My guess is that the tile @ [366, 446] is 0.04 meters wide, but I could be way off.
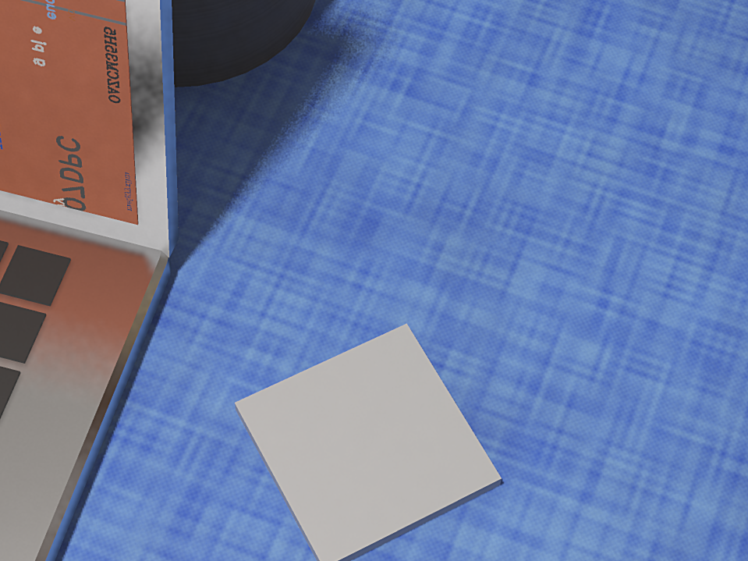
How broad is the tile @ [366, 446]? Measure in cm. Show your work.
Depth ~ 42.5 cm
Endpoints: (278, 488), (453, 400)
Size in the image = sqrt((453 - 278)**2 + (488 - 400)**2) = 196 px
Focal length ~ 1520 px
Actual size = depth * size in the image / focal length = 42.5 * 196 / 1520 = 5.5 cm
